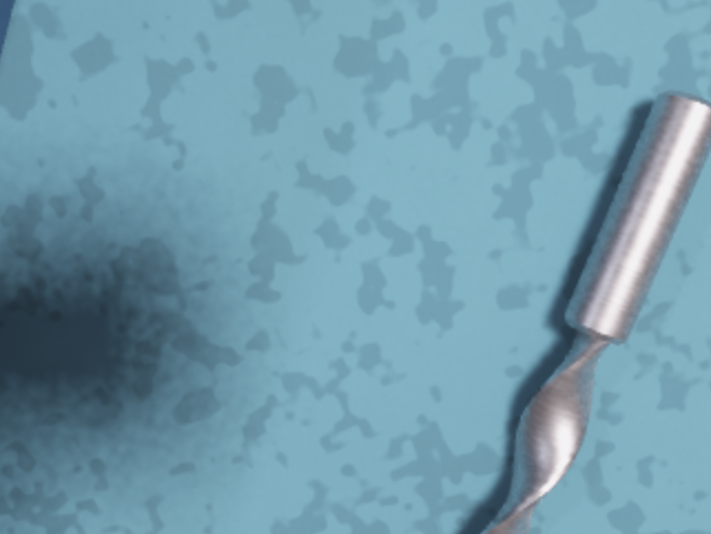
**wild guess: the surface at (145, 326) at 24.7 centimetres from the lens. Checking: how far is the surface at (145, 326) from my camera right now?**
13.8 centimetres

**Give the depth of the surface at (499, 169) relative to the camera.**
13.3 centimetres

